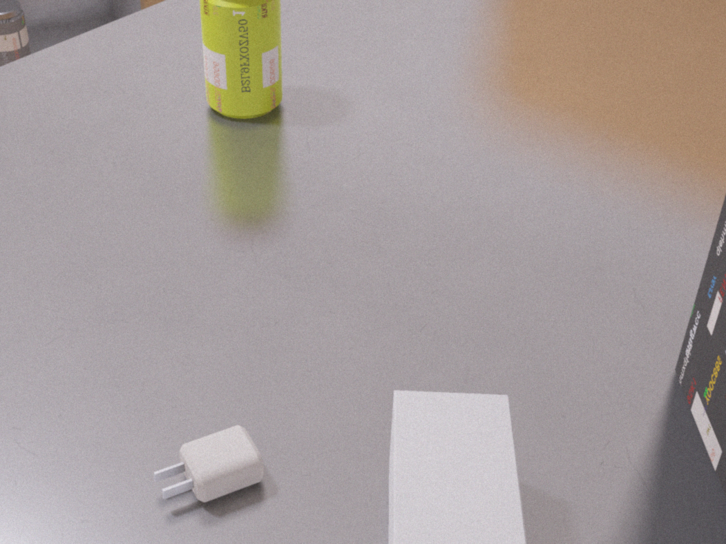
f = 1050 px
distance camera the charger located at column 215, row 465 542mm
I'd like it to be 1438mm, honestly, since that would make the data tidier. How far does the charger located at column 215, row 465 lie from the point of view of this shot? 542mm
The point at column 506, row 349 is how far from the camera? 651mm
